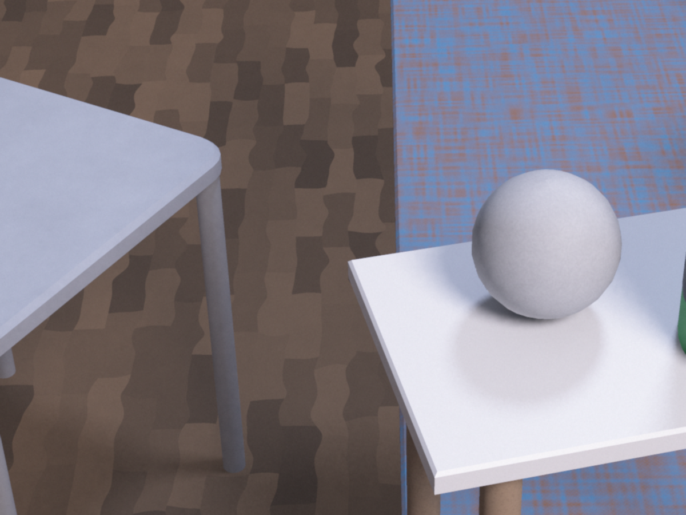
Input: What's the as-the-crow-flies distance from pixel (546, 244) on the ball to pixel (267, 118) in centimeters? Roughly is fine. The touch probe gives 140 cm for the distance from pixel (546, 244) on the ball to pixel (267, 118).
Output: 140 cm
